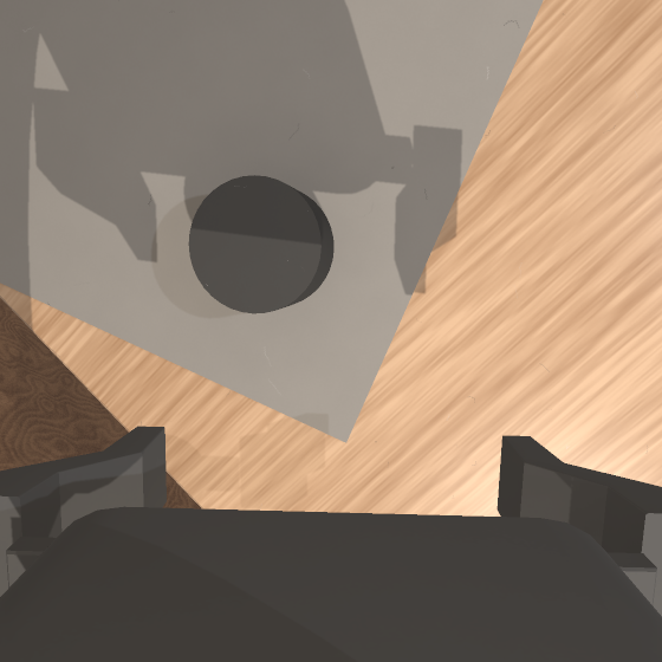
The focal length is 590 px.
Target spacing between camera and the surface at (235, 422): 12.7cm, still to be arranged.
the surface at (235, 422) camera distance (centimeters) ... 26.1
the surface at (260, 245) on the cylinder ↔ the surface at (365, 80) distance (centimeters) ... 8.1
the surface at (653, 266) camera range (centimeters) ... 22.7
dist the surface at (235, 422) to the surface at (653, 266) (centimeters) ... 18.3
